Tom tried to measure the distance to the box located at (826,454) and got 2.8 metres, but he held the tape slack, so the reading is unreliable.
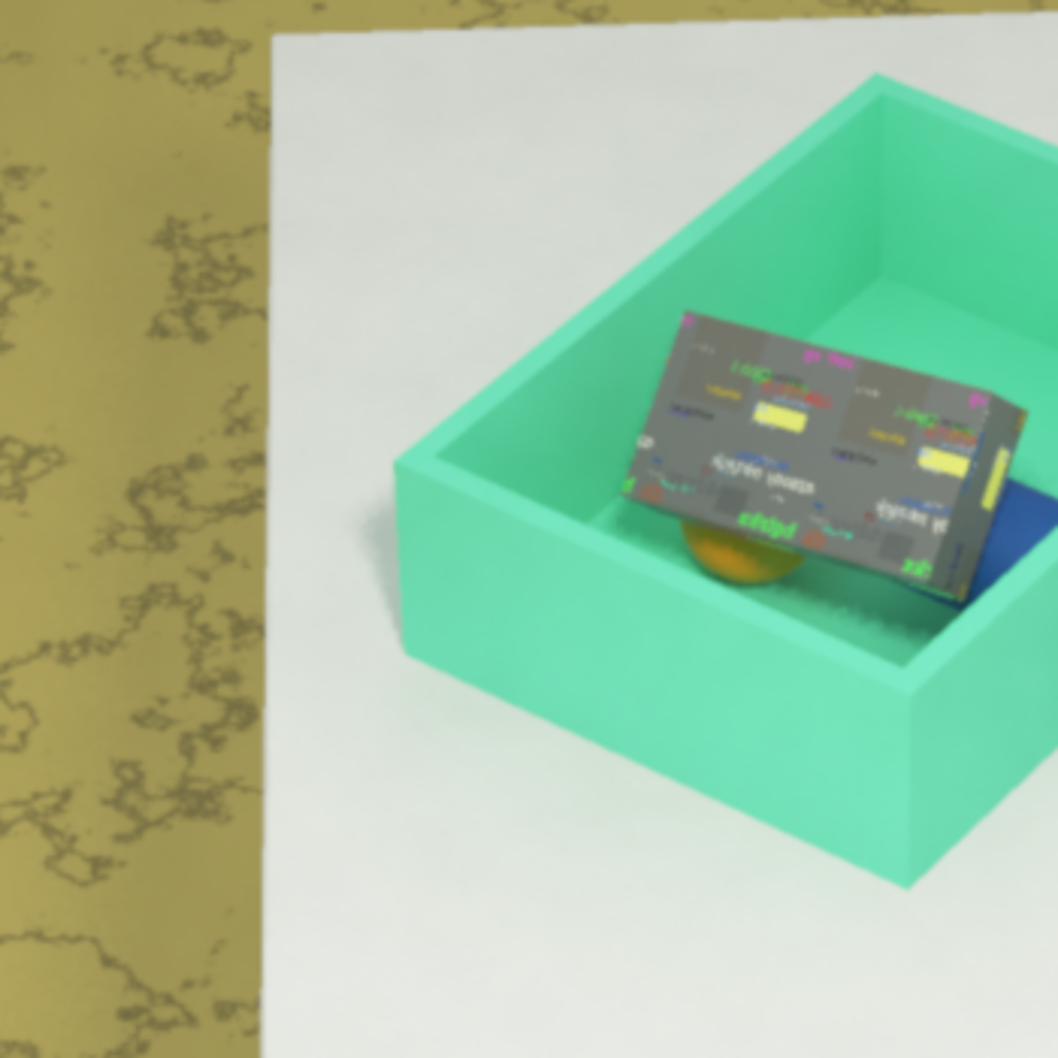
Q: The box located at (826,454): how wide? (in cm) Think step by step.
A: Depth ~ 312.5 cm
Endpoints: (796, 550), (852, 355)
Span in pixels = sqrt((852 - 796)**2 + (550 - 355)**2) = 203 px
Focal length ~ 6560 px
True span = depth * span in pixels / focal length = 312.5 * 203 / 6560 = 9.7 cm
